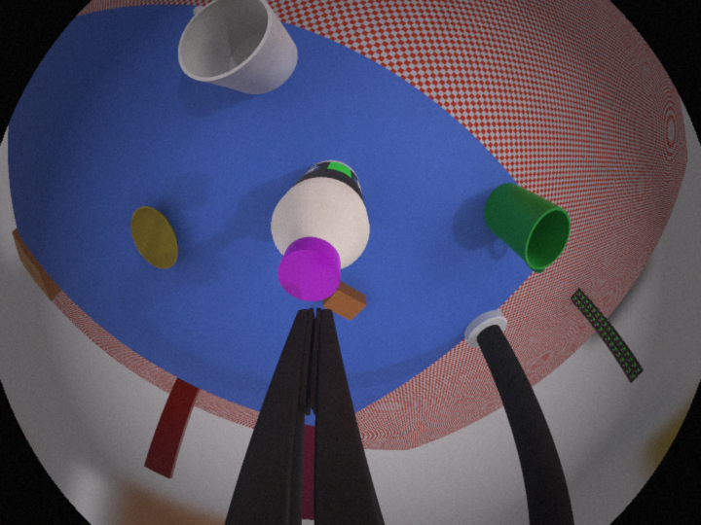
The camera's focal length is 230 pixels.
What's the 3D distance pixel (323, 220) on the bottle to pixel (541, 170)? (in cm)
152.9 cm.
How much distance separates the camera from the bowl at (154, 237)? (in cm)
26.9 cm.
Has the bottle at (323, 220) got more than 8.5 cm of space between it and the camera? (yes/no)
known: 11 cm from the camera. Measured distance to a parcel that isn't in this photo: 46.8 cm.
Yes.
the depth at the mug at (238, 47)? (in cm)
13.6 cm.
